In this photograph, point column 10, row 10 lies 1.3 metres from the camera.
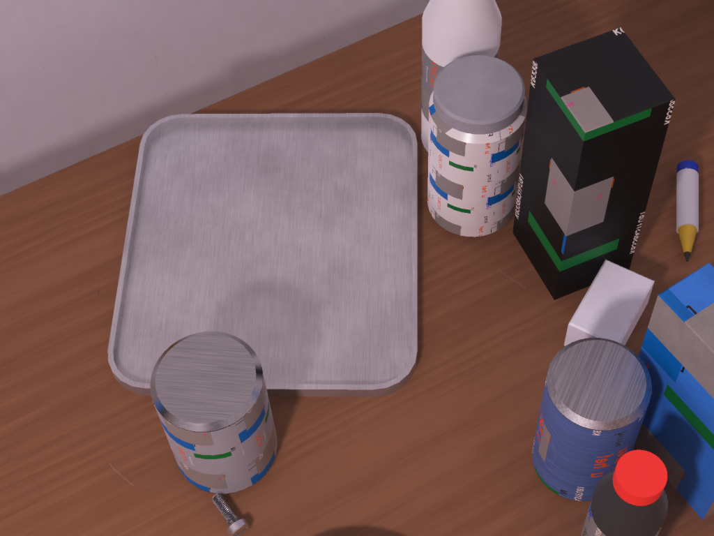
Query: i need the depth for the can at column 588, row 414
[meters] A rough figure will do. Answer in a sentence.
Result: In camera coordinates, the can at column 588, row 414 has a depth of 0.85 metres.
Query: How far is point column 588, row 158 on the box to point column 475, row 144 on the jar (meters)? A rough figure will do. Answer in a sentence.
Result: Measured in 3D, the distance from point column 588, row 158 on the box to point column 475, row 144 on the jar is 0.11 metres.
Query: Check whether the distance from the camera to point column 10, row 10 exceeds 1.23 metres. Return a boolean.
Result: true
